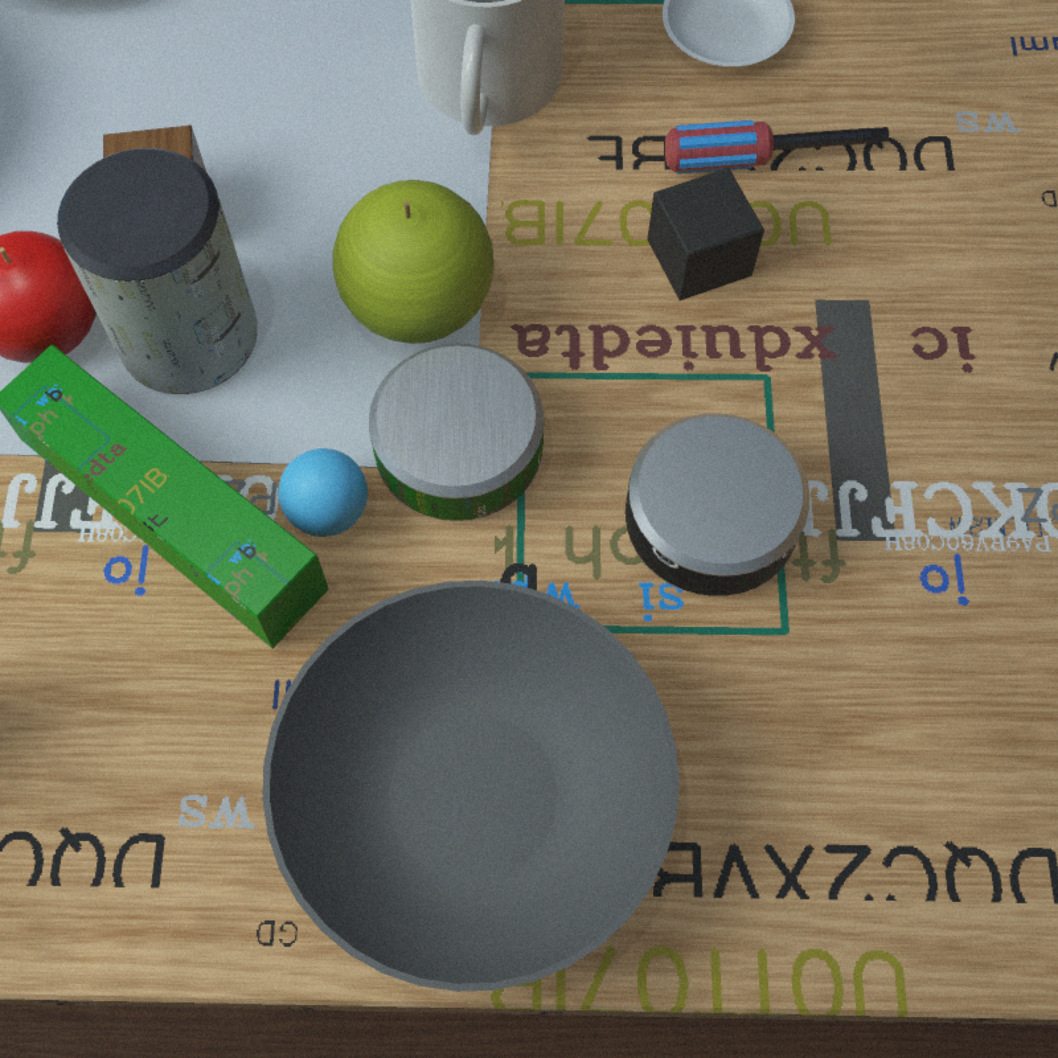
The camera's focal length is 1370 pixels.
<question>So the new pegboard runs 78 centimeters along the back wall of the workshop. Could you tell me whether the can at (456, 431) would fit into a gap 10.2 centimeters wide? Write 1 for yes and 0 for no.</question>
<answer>1</answer>
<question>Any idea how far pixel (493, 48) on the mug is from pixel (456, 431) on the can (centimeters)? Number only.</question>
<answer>21.7</answer>
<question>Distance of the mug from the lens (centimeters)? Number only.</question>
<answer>72.3</answer>
